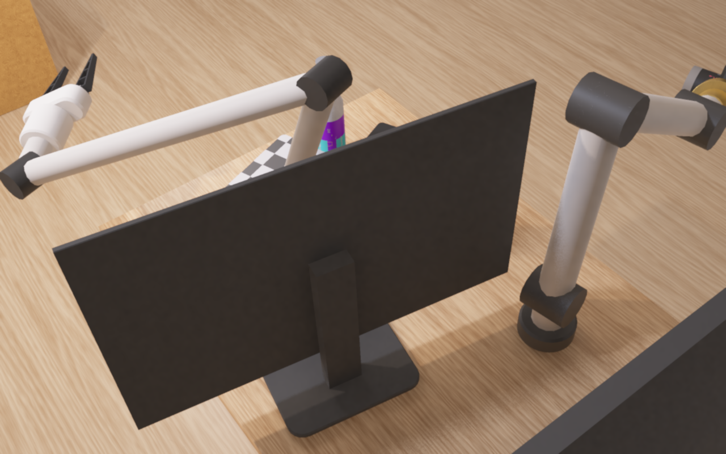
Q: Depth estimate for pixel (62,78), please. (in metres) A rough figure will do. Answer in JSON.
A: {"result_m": 1.52}
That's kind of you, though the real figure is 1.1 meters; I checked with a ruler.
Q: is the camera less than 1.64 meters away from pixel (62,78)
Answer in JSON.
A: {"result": true}
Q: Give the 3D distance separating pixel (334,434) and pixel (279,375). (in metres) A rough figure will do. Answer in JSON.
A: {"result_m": 0.09}
